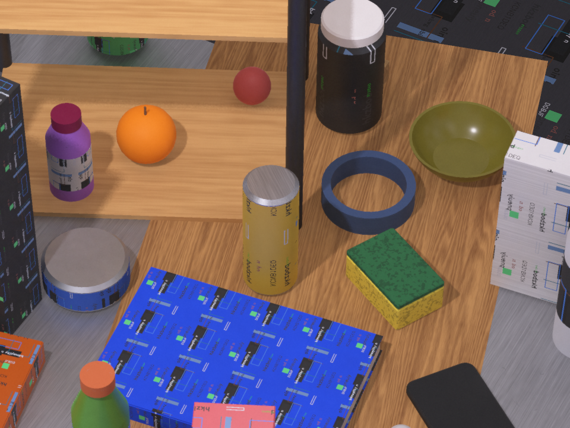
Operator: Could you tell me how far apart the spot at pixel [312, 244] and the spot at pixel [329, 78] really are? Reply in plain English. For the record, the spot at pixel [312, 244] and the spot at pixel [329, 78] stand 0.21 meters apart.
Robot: I'll go with the given 0.21 meters.
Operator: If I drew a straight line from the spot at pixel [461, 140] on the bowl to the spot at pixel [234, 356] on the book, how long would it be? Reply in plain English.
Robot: It comes to 0.46 meters.
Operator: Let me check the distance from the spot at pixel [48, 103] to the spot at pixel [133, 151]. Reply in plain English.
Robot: Straight line: 0.17 meters.
